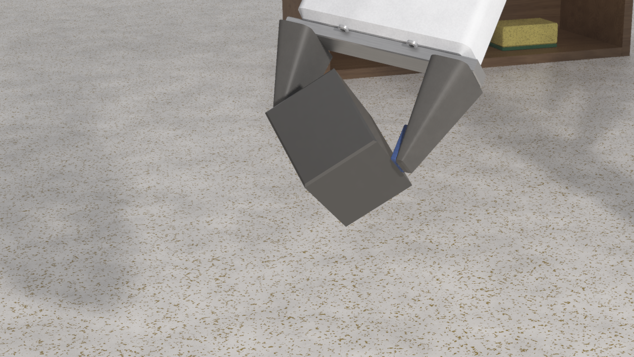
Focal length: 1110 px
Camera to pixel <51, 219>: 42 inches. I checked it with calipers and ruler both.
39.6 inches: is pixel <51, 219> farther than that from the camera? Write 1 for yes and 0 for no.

1

